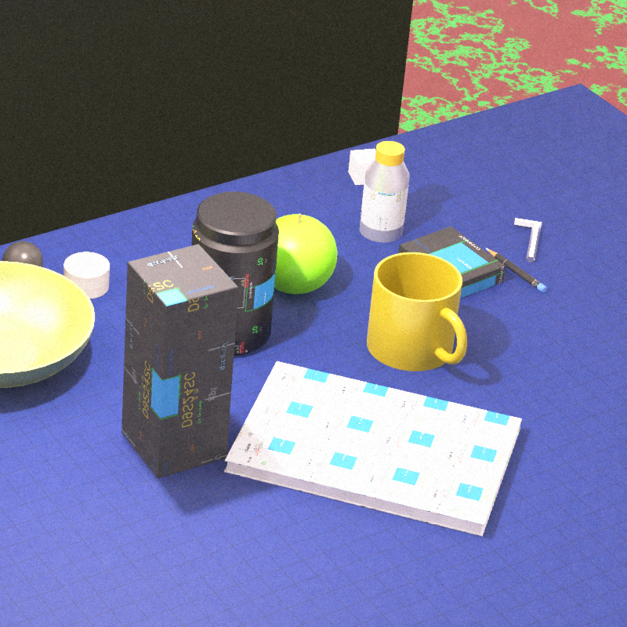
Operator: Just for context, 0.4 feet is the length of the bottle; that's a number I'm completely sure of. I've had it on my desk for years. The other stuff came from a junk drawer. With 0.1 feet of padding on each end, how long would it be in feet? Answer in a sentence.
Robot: That would be 0.6 feet.
